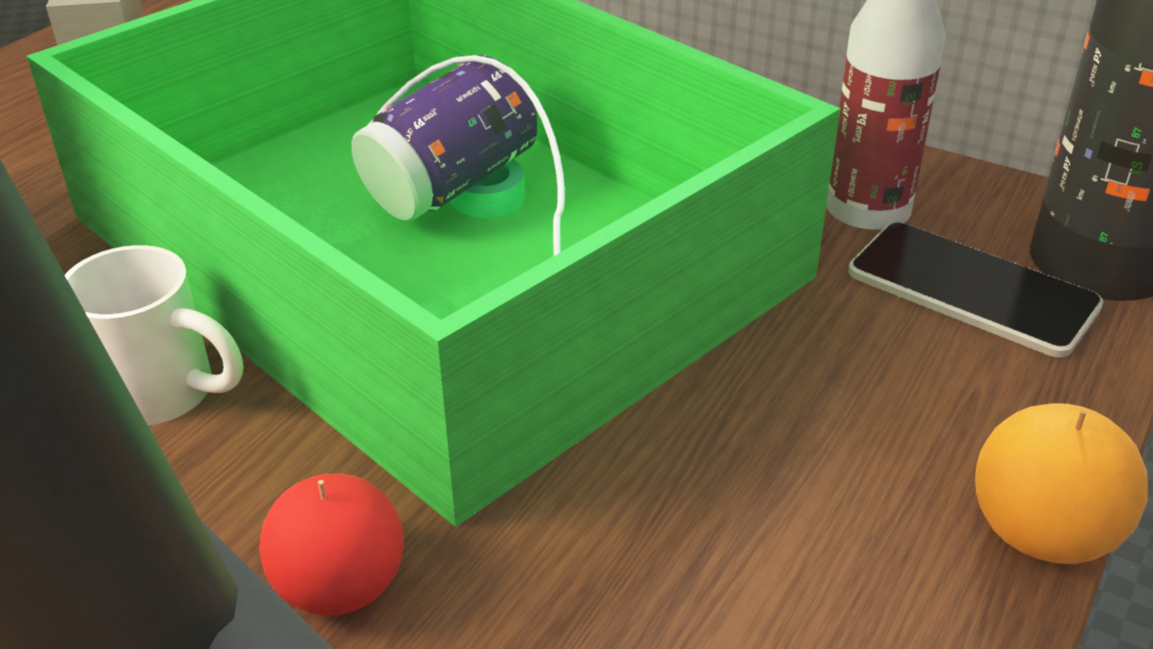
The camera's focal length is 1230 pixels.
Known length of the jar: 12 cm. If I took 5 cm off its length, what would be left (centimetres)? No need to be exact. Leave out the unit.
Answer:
7
